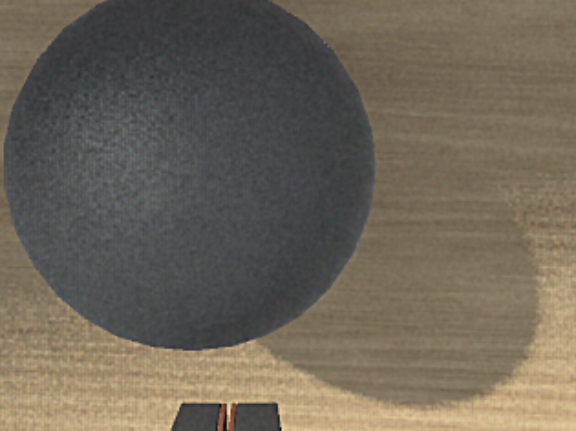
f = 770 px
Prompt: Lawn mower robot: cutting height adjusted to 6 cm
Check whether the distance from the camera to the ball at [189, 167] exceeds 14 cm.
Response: no

